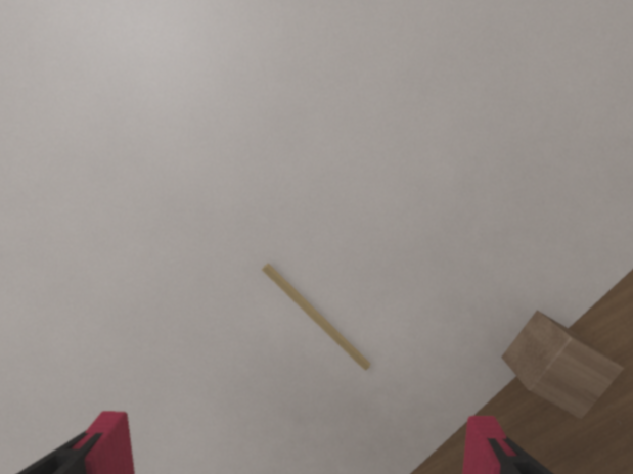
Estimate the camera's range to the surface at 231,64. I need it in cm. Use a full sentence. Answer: The surface at 231,64 sits 17.3cm from the camera.
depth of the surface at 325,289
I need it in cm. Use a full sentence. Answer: Measured from the camera, the surface at 325,289 is 19.6cm away.
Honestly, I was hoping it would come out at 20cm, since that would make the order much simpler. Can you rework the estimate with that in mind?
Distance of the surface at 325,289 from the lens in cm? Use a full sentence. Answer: The z-distance from the camera to the surface at 325,289 is 19.6cm.
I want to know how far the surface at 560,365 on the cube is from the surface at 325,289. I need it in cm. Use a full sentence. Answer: Measured in 3D, the distance from the surface at 560,365 on the cube to the surface at 325,289 is 10.2cm.
